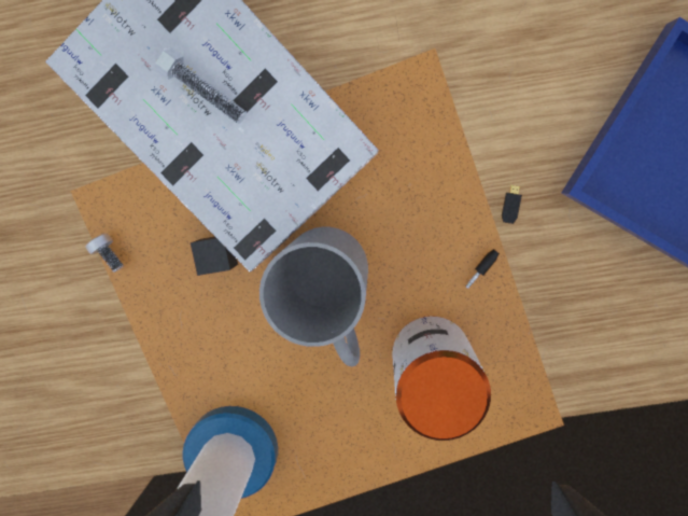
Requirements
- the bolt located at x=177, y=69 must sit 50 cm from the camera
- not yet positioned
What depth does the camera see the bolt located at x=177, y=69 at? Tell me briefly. 44 cm or so.
